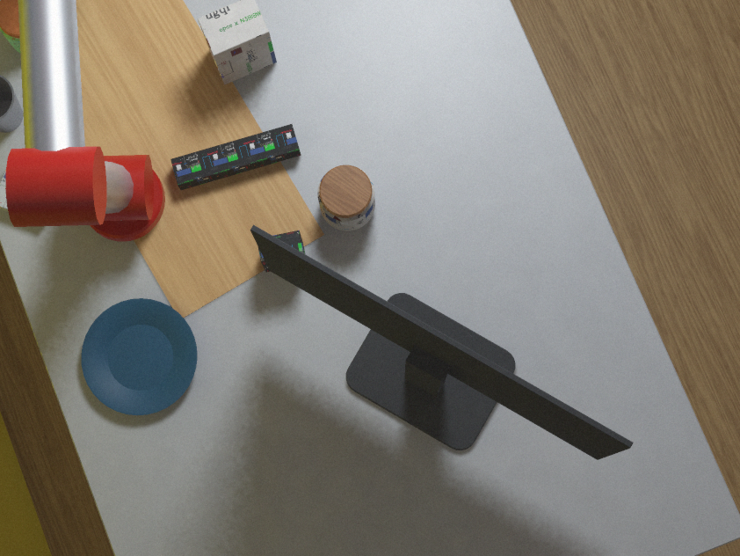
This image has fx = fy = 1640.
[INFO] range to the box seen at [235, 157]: 2.53 metres
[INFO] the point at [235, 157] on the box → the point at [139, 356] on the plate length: 0.34 metres
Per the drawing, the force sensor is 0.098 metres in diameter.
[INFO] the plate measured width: 0.18 metres
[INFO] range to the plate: 2.52 metres
